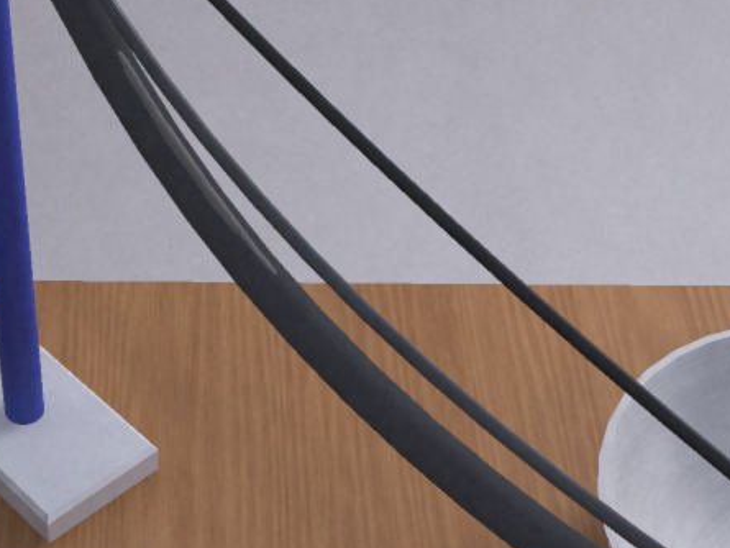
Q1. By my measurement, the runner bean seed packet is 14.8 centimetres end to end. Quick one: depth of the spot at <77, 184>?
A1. 211.5 centimetres

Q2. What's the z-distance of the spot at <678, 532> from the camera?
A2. 59.5 centimetres

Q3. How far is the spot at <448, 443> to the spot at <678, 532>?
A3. 21.4 centimetres

